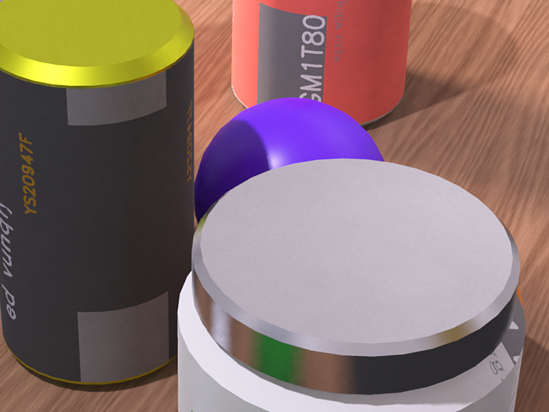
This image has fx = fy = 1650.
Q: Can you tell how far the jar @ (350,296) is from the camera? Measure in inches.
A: 14.7 inches.
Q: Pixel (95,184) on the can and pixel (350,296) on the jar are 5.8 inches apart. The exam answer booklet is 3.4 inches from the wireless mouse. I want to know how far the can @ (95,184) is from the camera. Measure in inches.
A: 19.6 inches.
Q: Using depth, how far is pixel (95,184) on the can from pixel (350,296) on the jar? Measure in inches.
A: 5.8 inches.
